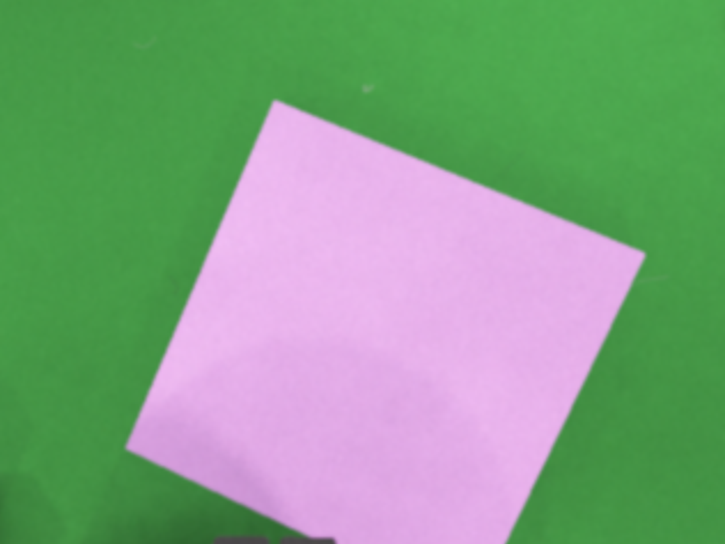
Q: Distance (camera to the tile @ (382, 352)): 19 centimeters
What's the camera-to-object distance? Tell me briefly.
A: That's given as 19 centimeters.
